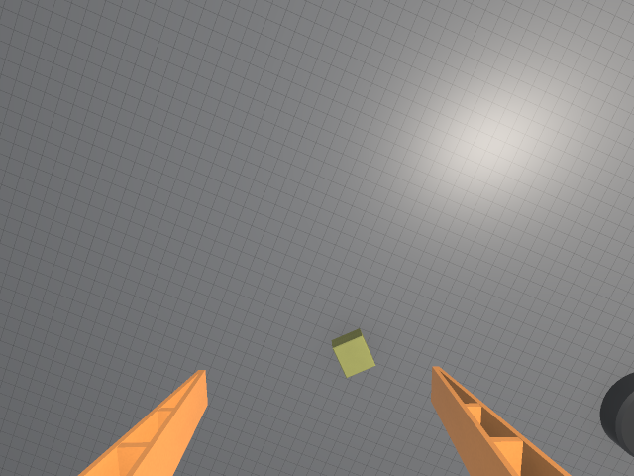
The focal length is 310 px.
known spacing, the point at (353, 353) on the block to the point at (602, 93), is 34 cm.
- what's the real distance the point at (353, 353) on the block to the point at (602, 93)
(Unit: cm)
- 34 cm.
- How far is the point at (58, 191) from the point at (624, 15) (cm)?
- 55.4 cm.
